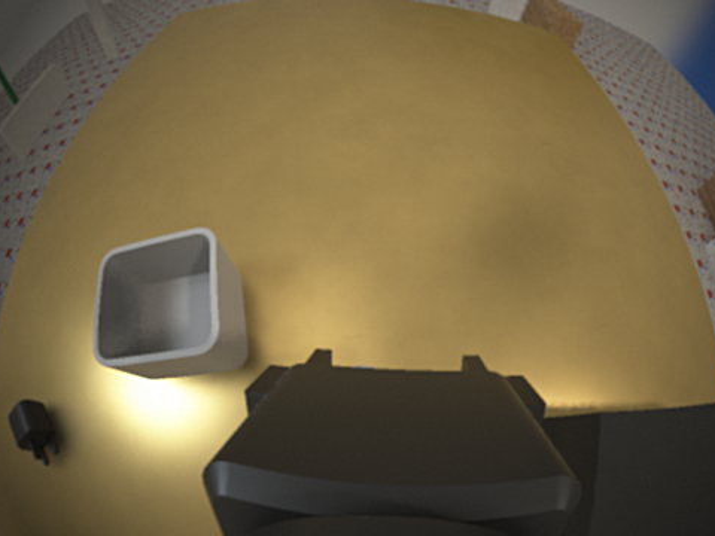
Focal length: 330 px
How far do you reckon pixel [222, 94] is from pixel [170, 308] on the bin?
roughly 0.282 meters

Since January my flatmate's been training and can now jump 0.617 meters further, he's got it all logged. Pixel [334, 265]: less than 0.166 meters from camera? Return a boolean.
false

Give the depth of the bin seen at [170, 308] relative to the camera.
Close to 0.242 meters.

